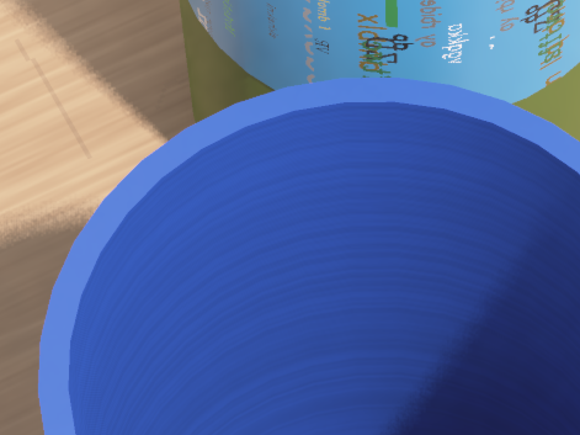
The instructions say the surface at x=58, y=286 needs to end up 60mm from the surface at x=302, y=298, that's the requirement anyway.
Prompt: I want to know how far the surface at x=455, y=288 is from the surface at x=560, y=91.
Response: 42mm

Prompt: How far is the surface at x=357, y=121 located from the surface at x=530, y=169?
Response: 19mm

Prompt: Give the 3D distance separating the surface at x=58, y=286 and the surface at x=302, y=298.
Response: 52mm

